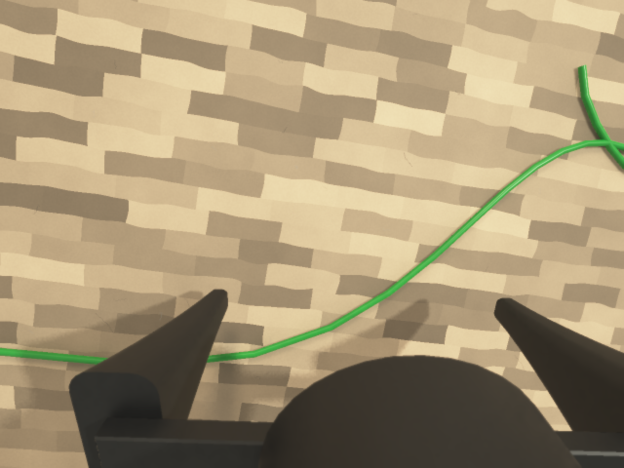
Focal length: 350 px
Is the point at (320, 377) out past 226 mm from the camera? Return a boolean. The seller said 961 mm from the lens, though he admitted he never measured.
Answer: False
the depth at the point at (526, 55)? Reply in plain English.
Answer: Looks like 160 mm.
